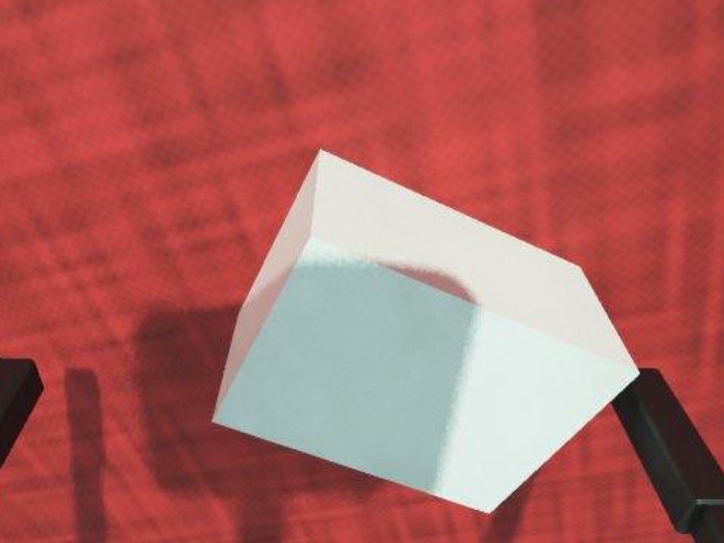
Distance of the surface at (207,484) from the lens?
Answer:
roughly 171 mm
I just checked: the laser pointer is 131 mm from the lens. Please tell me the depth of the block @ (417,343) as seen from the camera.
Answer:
roughly 99 mm
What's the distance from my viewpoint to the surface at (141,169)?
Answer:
roughly 115 mm
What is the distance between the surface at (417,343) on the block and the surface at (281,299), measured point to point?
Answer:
roughly 24 mm
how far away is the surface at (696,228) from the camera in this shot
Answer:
roughly 125 mm
